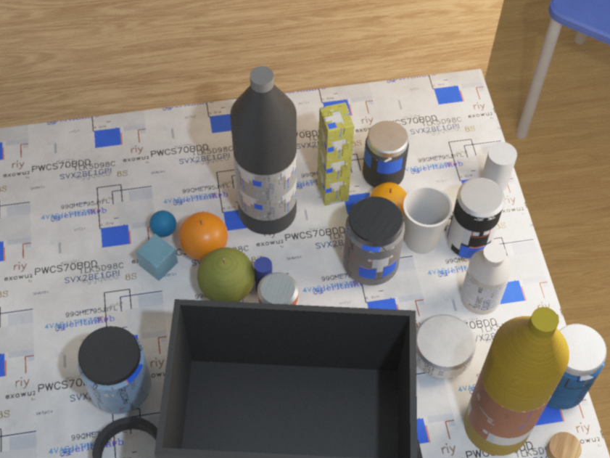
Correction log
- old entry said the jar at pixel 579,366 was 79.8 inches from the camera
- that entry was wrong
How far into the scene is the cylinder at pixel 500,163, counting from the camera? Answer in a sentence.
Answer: It's about 58.8 inches away.
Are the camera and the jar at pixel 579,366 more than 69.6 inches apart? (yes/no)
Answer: no
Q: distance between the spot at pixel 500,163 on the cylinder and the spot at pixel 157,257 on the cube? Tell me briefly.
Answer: ~20.4 inches
